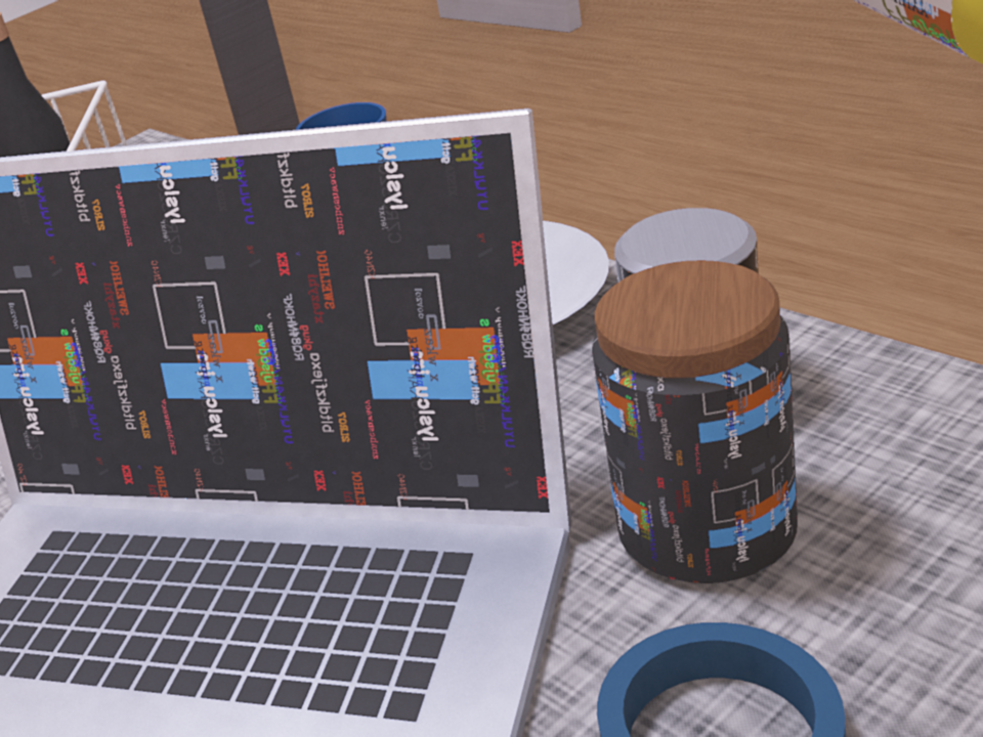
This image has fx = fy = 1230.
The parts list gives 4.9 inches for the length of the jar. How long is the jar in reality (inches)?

4.9 inches

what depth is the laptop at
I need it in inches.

22.1 inches

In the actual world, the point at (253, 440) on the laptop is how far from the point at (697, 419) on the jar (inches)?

8.1 inches

